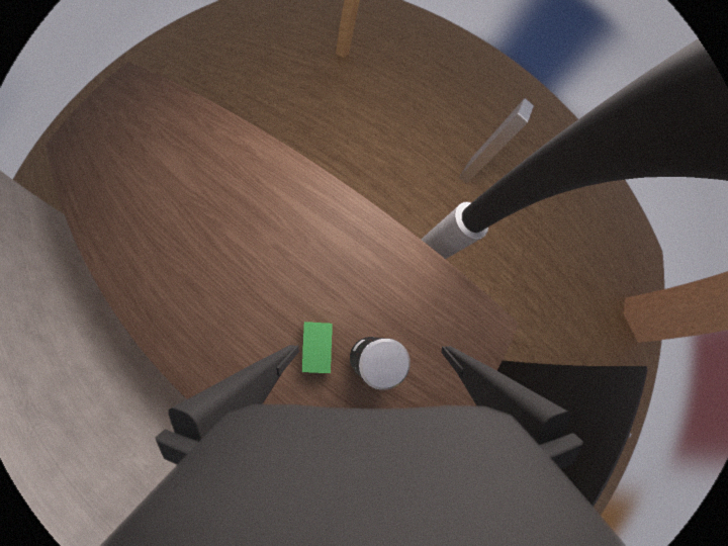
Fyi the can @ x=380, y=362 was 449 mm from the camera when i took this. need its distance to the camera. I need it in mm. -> The camera is 449 millimeters from the can @ x=380, y=362.
